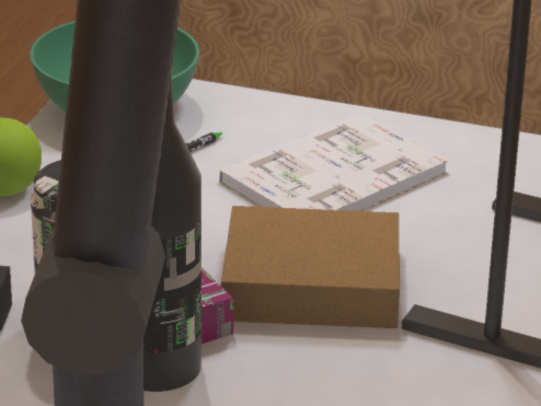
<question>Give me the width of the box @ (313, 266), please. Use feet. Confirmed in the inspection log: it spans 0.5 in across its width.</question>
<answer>That 0.5 in doesn't fit this picture. I'd estimate 0.5 feet.</answer>
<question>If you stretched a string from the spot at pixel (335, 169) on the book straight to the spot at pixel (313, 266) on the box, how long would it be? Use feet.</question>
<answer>Approximately 0.7 feet.</answer>
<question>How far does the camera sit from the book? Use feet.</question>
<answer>Approximately 6.1 feet.</answer>
